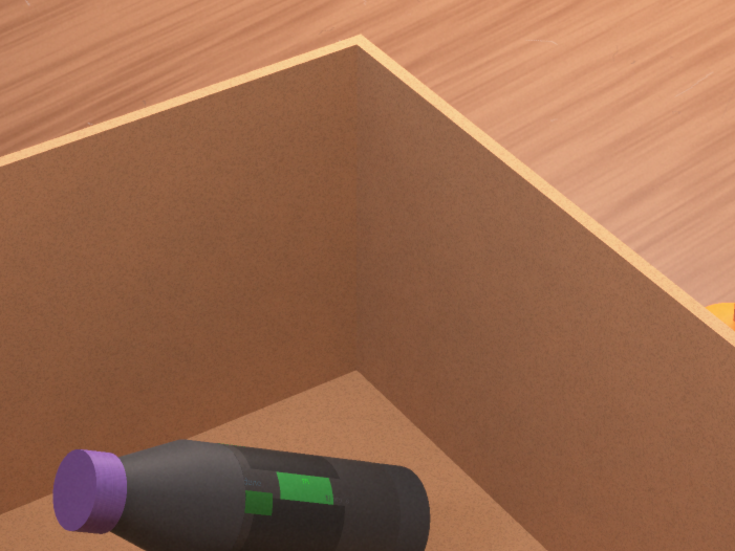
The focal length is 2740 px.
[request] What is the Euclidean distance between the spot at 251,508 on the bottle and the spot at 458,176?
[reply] 156 millimeters
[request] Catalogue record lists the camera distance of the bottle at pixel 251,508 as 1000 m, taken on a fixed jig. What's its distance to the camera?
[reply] I think there's been a mix-up: it looks like 1020 millimeters, not 1000 m.
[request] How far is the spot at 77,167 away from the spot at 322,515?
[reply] 163 millimeters
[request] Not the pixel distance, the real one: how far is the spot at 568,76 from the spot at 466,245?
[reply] 339 millimeters
